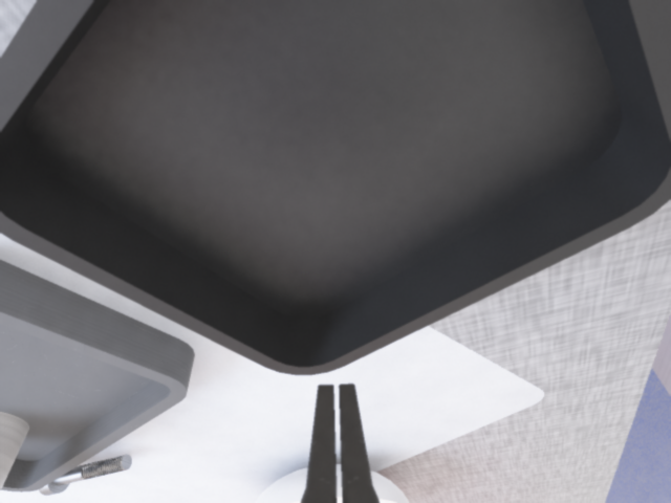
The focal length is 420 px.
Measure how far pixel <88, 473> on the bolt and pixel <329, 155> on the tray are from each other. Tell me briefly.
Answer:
About 0.283 m apart.
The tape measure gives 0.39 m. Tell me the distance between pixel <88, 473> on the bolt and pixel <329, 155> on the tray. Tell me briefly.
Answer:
According to the information above, 0.39 m.
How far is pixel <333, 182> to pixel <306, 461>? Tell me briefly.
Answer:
0.356 m
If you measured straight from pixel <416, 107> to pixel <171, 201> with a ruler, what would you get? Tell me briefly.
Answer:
0.118 m
